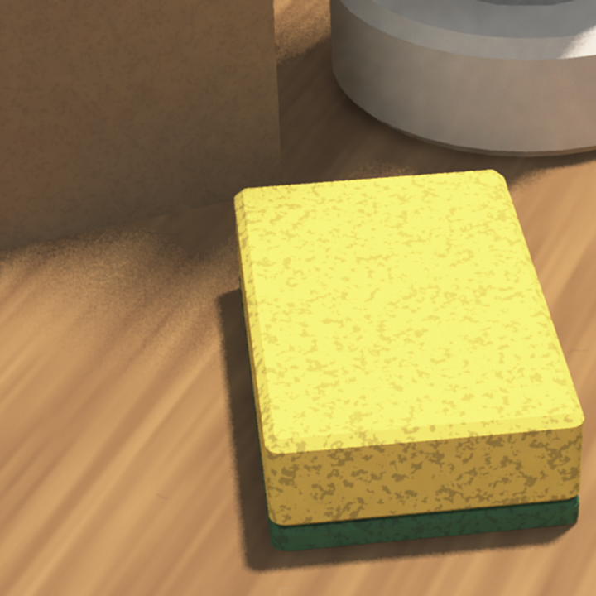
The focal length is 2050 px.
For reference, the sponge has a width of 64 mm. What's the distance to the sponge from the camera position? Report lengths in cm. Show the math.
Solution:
True size = 6.4 cm (given)
Opposite edges: (250, 371), (558, 342)
Size in the image = √((558 - 250)² + (371 - 342)²) = 309 px
Depth = focal length · true size / size in the image = 2050 · 6.4 / 309 = 42.5 cm
